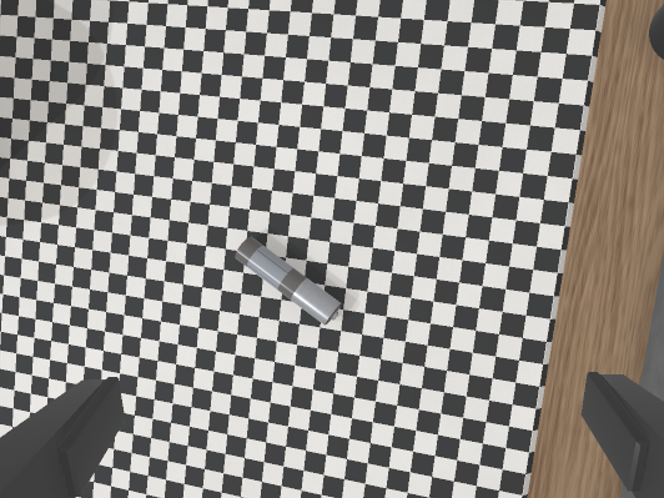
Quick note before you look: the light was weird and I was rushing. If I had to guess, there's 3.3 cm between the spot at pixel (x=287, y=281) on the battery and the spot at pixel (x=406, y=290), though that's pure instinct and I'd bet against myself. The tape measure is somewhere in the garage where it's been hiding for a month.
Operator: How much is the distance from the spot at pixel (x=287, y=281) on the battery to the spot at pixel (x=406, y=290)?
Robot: Approximately 4.5 cm
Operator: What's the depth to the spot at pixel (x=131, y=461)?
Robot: Approximately 26 cm
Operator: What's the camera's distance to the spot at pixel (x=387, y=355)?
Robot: Approximately 23 cm
